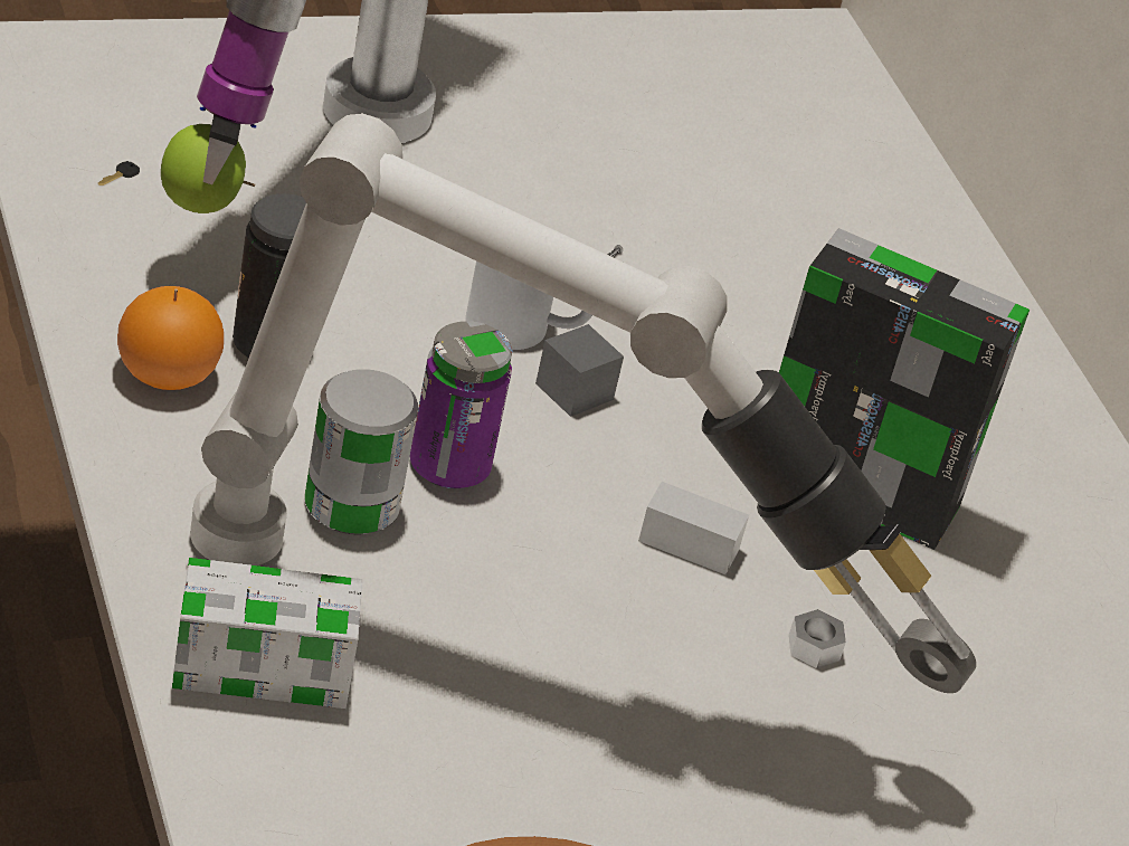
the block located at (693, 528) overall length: 0.08 m.
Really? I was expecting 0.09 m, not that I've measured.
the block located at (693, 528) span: 0.08 m.
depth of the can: 2.13 m.
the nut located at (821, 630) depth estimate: 2.19 m.
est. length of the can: 0.13 m.
